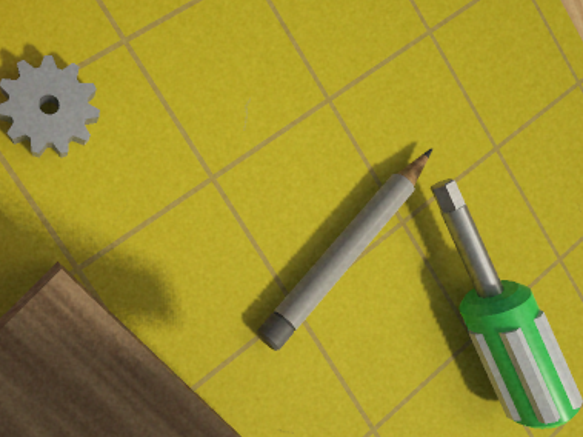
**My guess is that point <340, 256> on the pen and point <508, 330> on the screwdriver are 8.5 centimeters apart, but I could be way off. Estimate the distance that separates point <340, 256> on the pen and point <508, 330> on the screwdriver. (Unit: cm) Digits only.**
6.3

